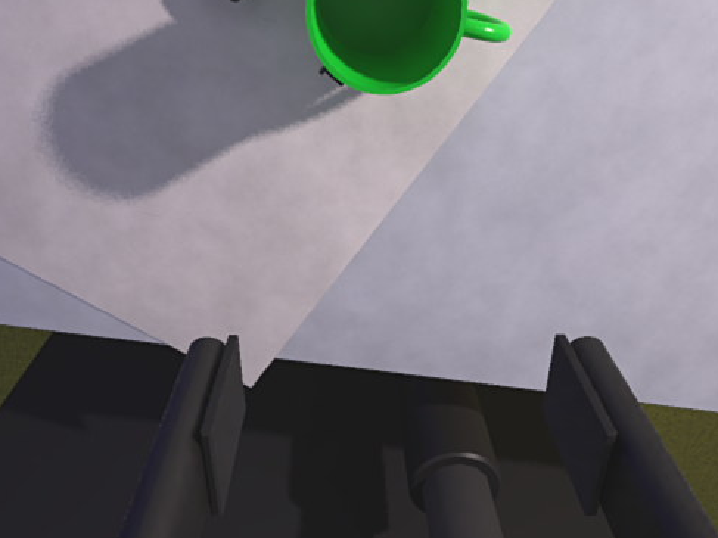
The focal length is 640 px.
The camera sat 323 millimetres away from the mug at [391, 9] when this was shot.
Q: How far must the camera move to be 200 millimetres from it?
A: Going by the figure you gave, it's 123 millimetres.
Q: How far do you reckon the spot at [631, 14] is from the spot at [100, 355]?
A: 602 millimetres
